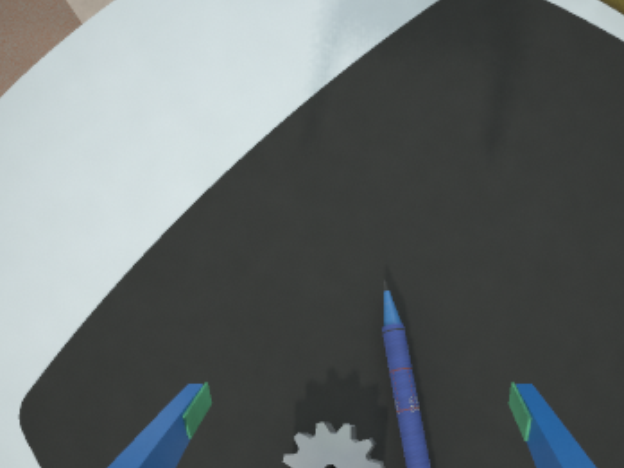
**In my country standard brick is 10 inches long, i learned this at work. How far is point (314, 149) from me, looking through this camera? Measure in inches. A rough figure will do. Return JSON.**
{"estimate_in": 11}

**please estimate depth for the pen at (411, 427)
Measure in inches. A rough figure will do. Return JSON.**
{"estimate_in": 7}

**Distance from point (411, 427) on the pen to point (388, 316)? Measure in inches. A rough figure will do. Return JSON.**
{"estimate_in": 2}

